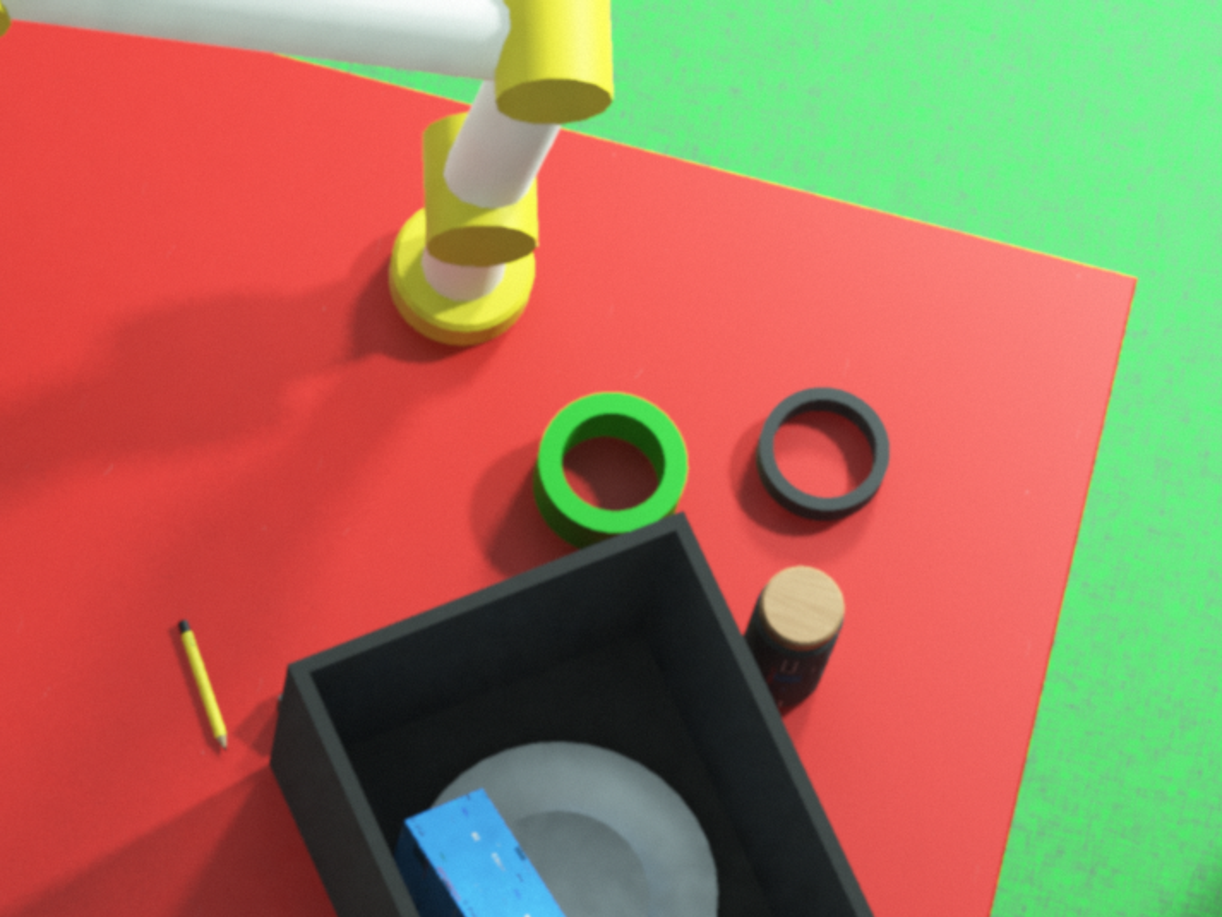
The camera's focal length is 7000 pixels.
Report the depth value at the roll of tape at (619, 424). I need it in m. 5.08
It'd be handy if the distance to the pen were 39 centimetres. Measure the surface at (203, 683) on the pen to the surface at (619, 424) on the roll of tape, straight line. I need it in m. 0.36
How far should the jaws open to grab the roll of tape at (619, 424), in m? 0.11
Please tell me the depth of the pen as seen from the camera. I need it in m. 5.01
